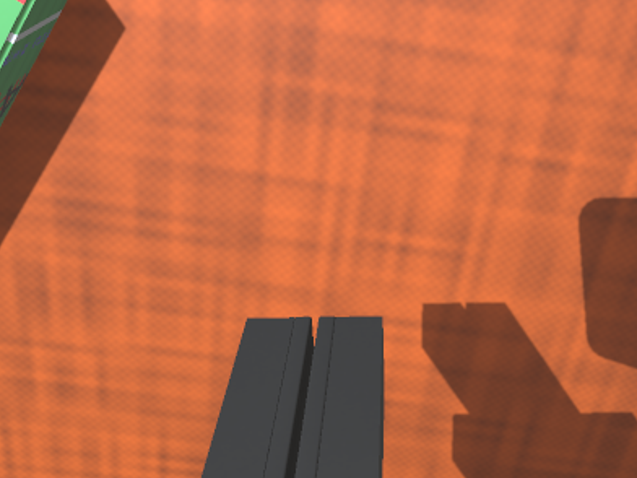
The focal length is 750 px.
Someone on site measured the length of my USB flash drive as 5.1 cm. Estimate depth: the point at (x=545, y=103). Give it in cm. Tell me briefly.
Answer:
About 14.9 cm.
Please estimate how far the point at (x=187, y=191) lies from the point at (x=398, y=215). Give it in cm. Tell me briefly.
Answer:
About 4.6 cm.
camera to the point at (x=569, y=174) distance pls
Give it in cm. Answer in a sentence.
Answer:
It's roughly 15.6 cm from the lens.
